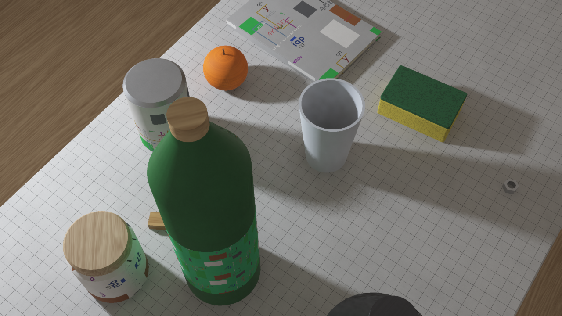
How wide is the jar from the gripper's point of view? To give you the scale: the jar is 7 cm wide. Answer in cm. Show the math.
Real span = 7.0 cm (given)
So the width is 7.0 cm.
